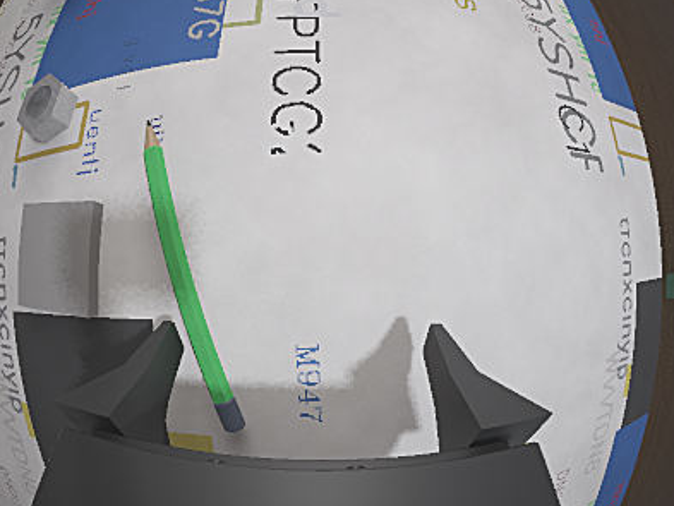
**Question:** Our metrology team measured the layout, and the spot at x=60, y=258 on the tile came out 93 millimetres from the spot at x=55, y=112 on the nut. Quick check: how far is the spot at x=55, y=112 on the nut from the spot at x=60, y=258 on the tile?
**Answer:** 93 millimetres

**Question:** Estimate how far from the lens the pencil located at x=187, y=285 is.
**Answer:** approximately 151 millimetres

